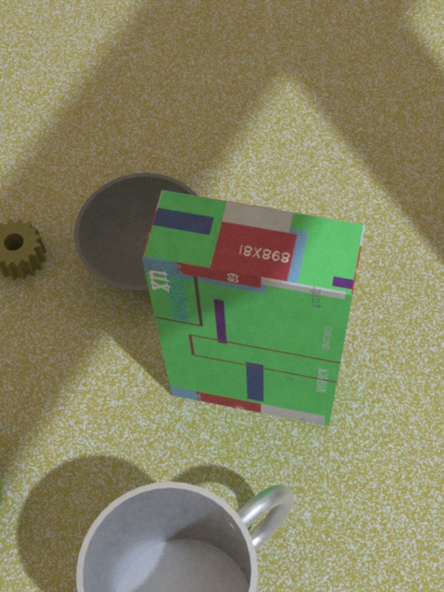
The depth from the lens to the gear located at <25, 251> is 66 cm.
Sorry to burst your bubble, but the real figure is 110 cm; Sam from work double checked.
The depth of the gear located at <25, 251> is 110 cm.
